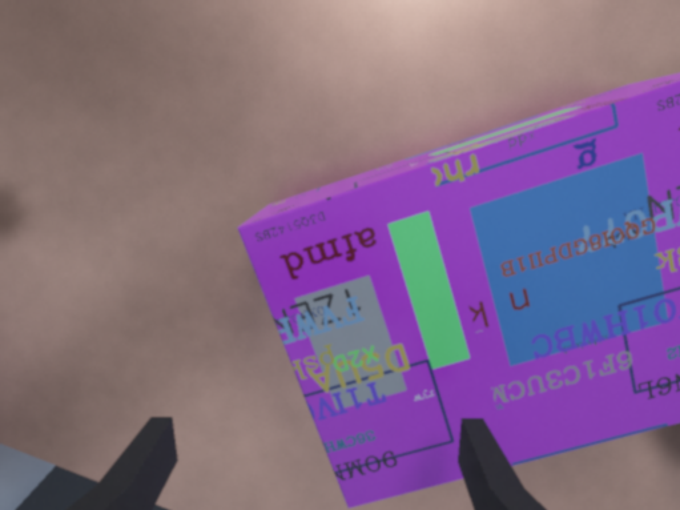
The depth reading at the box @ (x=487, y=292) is 15.7 cm.
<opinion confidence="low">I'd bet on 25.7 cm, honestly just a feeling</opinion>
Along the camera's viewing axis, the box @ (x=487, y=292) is 15.7 cm out.
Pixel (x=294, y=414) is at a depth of 24.6 cm.
